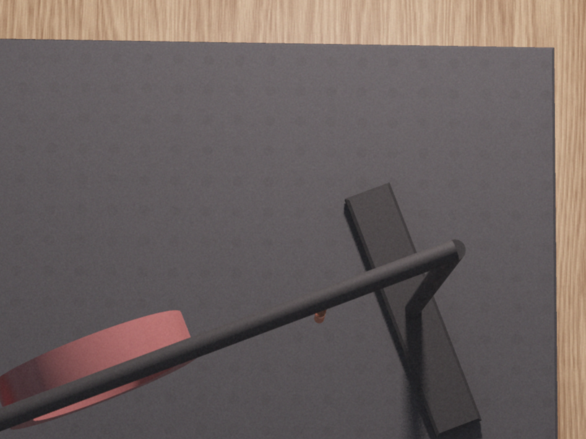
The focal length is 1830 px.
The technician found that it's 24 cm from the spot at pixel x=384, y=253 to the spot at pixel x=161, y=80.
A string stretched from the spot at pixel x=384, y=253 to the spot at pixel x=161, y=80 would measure 24 cm.
